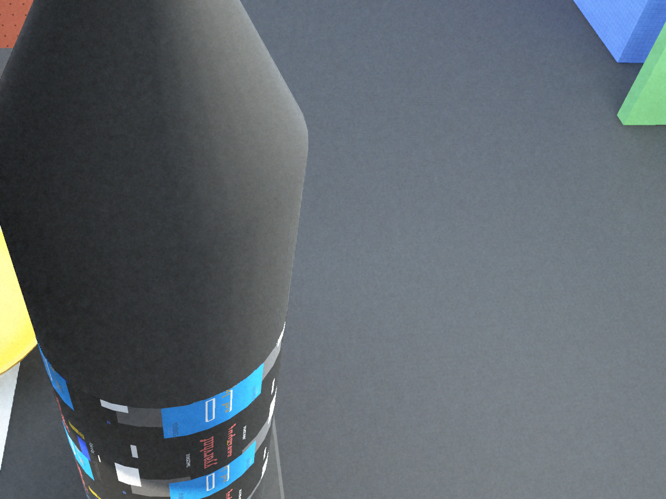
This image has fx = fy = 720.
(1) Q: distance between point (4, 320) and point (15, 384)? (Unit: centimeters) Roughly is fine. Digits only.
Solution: 4
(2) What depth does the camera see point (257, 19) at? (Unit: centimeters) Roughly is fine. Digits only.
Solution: 190
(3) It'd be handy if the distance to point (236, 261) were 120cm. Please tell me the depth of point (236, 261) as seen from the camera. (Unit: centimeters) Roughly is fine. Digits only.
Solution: 19
